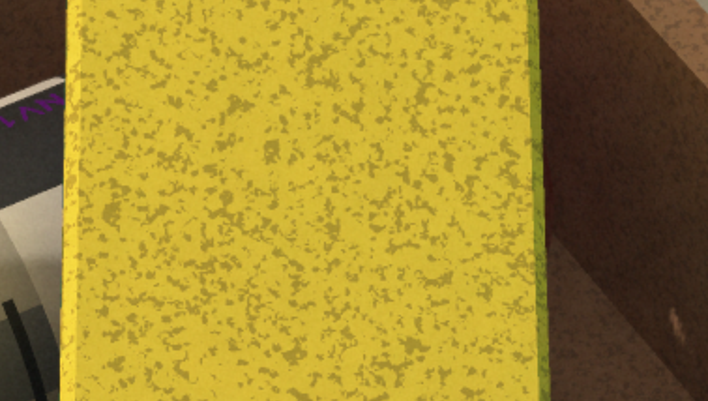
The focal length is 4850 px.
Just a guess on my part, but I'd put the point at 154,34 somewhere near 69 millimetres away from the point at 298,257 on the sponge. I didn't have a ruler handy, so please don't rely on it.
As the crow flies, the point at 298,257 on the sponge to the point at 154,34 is 44 millimetres.
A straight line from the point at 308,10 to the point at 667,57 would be 73 millimetres long.
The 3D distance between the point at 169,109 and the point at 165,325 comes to 37 millimetres.
